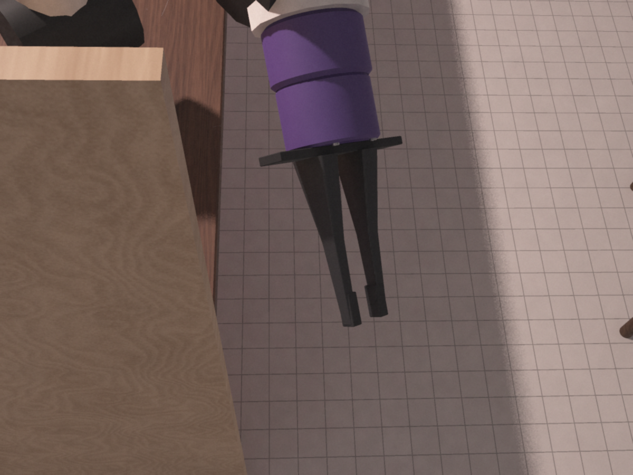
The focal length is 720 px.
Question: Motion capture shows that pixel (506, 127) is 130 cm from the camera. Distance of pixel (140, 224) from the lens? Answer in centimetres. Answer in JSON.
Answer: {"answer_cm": 32.7}

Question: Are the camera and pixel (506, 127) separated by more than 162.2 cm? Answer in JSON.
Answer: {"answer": false}

